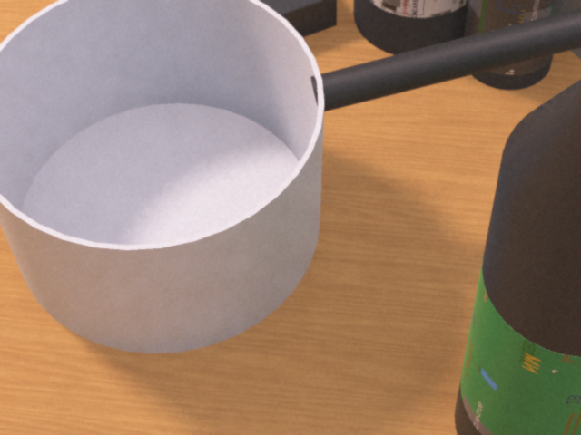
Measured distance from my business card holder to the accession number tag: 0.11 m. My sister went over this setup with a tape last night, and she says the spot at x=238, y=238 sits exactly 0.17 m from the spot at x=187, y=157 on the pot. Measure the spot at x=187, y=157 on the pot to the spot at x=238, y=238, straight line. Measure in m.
0.17
